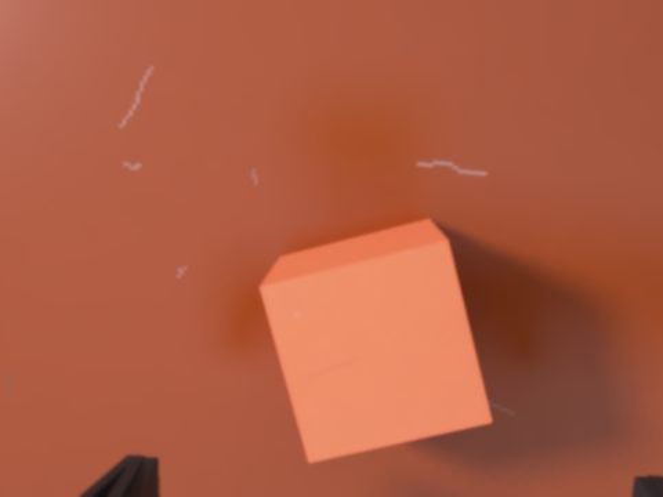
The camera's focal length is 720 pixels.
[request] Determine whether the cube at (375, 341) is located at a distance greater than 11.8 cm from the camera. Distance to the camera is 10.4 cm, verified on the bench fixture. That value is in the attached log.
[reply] No
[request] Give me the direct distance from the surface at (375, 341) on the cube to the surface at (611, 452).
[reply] Approximately 5.9 cm
